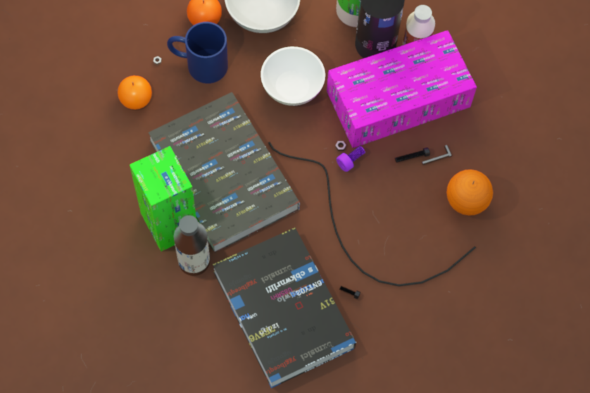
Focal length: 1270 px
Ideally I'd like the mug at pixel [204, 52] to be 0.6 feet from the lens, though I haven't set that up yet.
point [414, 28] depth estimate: 7.4 feet.
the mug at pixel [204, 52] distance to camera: 7.6 feet.
